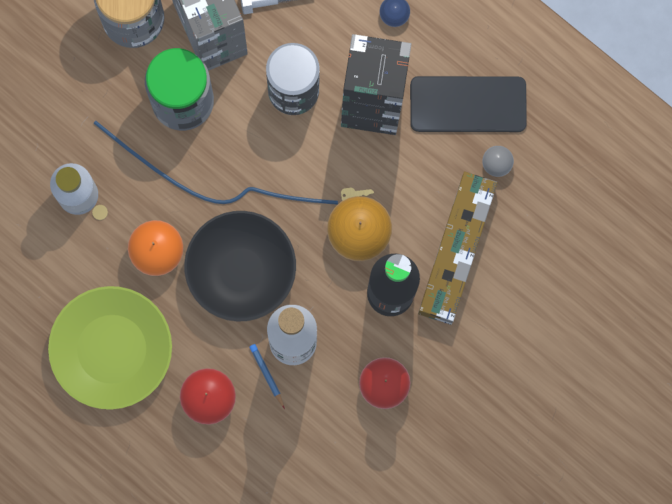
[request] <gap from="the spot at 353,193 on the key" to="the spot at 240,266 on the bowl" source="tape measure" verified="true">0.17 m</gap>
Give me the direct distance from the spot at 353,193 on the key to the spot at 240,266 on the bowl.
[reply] 0.17 m
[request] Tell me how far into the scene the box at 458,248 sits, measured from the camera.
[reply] 2.49 m
